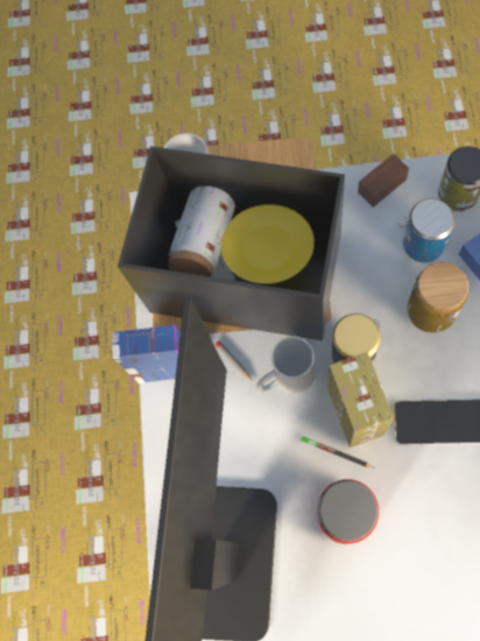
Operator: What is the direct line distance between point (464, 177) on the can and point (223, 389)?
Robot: 52.6 cm
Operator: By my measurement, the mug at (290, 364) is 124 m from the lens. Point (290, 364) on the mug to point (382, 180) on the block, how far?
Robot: 36 cm
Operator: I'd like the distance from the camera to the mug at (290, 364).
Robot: I think there's been a mix-up: it looks like 124 cm, not 124 m.
